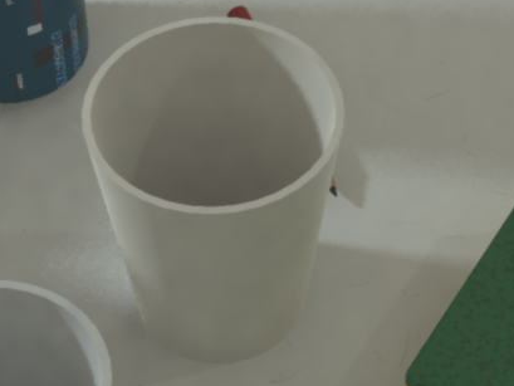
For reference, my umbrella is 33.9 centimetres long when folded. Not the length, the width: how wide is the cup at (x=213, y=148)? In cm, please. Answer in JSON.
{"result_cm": 8.4}
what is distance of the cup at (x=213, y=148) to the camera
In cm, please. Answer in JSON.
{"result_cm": 81.6}
